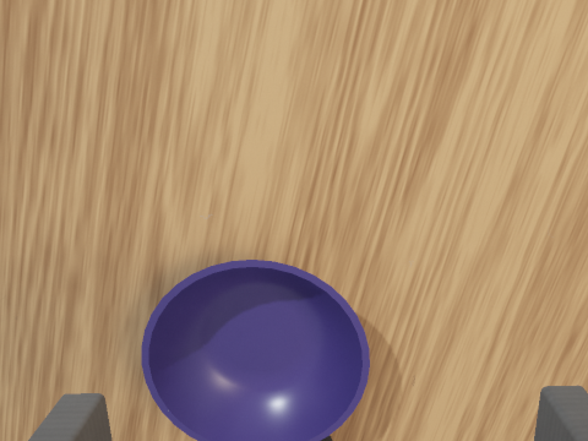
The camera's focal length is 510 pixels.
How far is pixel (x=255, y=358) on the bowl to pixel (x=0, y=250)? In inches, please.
4.7 inches
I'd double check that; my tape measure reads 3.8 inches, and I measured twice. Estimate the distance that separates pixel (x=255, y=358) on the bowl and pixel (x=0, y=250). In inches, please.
3.8 inches
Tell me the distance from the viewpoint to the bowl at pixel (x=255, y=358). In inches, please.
7.4 inches
